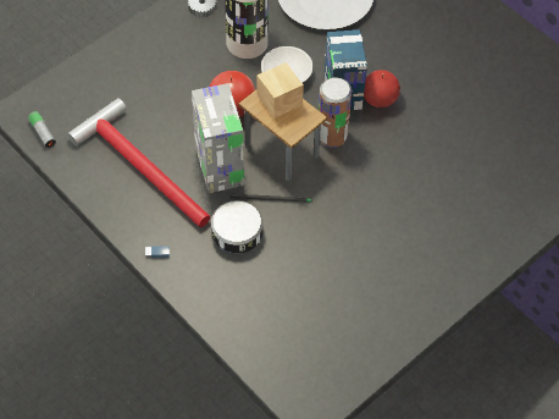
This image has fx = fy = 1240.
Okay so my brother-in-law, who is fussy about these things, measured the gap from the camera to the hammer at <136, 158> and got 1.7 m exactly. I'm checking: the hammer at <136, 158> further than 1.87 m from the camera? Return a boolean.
False
